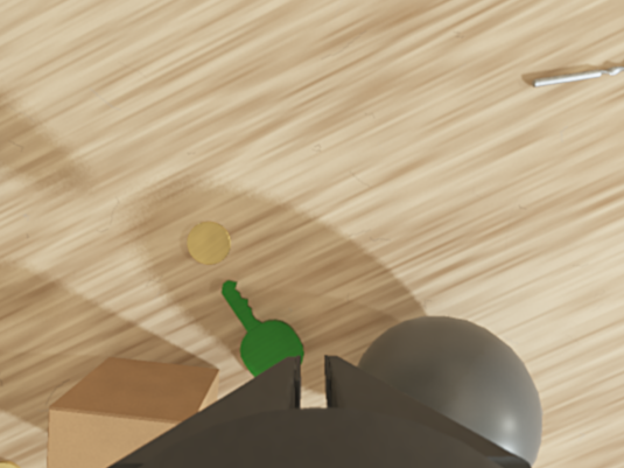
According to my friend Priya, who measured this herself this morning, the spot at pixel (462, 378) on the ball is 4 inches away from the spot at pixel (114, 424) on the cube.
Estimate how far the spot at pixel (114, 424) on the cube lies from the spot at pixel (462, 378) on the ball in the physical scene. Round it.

4 inches

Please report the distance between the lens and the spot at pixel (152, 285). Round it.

7 inches

